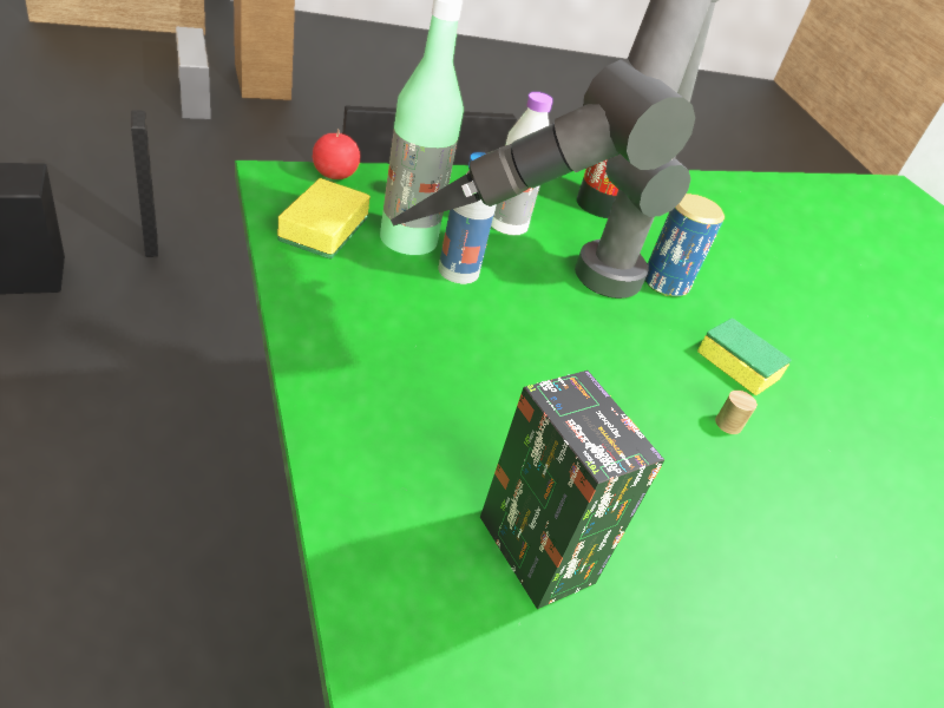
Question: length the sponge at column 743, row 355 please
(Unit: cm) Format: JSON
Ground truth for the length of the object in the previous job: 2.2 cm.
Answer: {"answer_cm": 9.6}

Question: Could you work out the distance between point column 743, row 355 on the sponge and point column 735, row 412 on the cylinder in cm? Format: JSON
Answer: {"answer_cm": 10.2}

